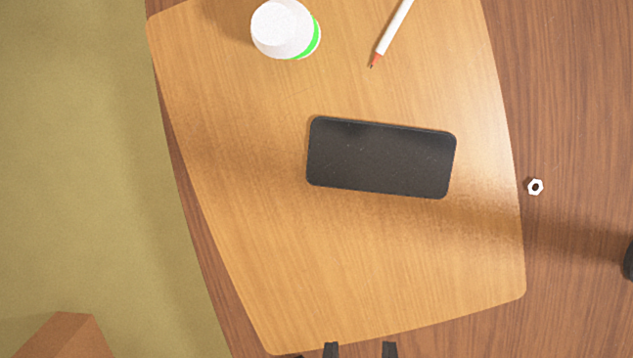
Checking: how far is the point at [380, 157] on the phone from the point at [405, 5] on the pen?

Approximately 15 centimetres.

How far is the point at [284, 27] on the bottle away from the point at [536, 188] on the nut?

Approximately 31 centimetres.

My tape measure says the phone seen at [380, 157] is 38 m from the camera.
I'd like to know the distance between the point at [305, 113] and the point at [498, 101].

Approximately 20 centimetres.

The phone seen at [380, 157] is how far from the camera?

About 38 centimetres, going by the photo. Is 38 m a typo?

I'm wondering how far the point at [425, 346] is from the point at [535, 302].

Approximately 15 centimetres.

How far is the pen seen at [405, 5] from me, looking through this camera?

Approximately 33 centimetres.

